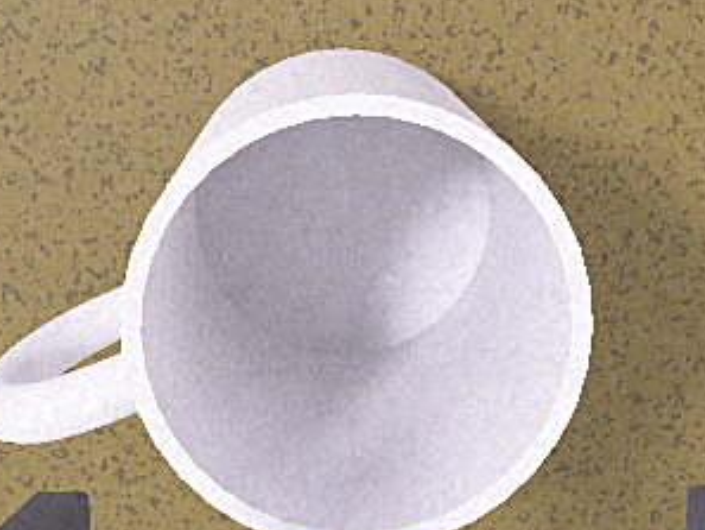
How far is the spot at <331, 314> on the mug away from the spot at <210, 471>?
96 millimetres
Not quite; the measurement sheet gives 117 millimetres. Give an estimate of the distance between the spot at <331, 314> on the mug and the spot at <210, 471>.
117 millimetres
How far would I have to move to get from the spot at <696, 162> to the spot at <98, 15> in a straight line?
164 millimetres
